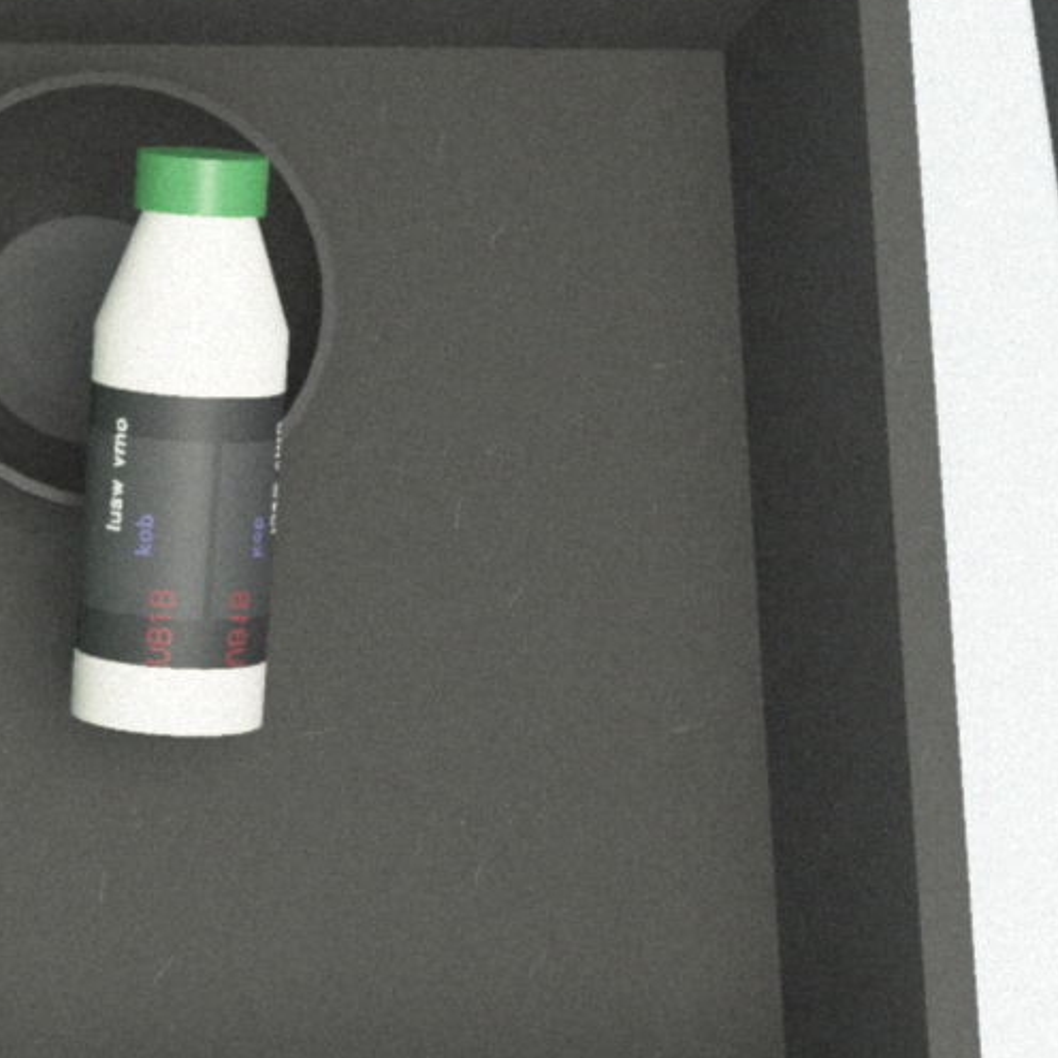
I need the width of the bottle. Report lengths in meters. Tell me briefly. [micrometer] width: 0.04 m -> 0.04 m wide.
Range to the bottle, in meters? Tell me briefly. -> Depth: 1.23 m.
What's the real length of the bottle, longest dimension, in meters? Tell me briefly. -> 0.12 m end to end.
